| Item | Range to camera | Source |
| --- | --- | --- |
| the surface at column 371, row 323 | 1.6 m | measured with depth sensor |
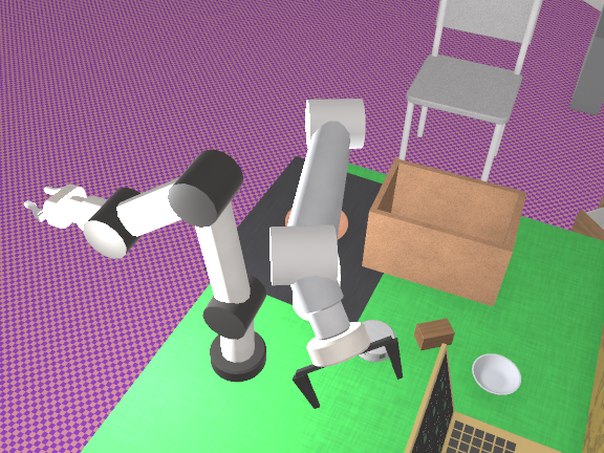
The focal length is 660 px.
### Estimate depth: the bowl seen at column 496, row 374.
About 1.55 m

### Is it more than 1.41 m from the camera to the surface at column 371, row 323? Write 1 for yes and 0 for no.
1

